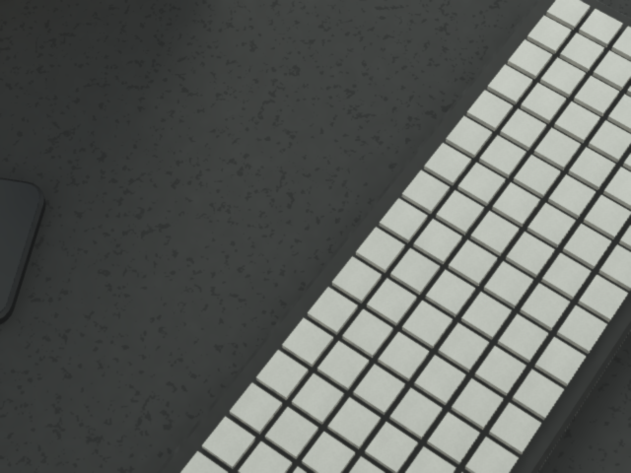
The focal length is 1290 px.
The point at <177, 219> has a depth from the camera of 24.1 in.
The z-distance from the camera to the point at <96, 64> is 25.8 in.
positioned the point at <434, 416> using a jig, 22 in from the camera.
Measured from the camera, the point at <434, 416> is 22 in away.
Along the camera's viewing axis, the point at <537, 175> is 24.4 in out.
